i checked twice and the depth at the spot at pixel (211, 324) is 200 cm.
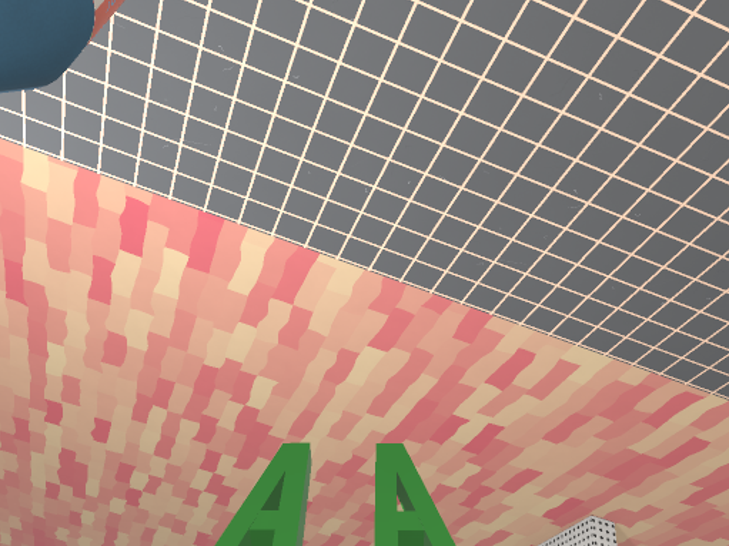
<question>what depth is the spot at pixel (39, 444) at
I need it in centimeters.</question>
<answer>Depth: 281.2 cm.</answer>
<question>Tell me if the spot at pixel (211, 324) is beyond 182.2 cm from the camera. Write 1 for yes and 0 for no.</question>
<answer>1</answer>
